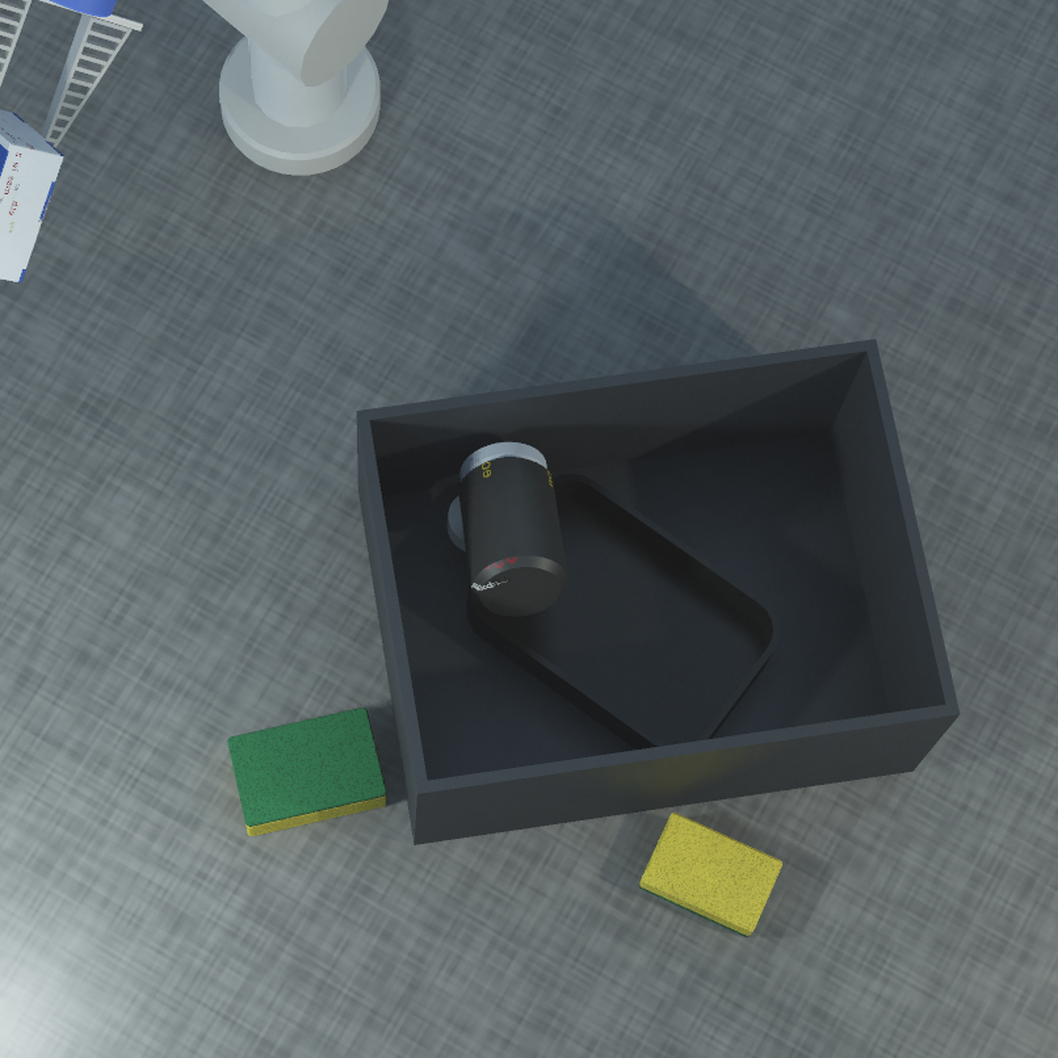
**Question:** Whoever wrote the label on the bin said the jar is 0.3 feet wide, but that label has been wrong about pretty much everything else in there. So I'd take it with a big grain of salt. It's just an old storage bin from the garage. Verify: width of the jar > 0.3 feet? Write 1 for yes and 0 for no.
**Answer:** 0

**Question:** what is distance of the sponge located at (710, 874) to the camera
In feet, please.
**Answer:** 6.4

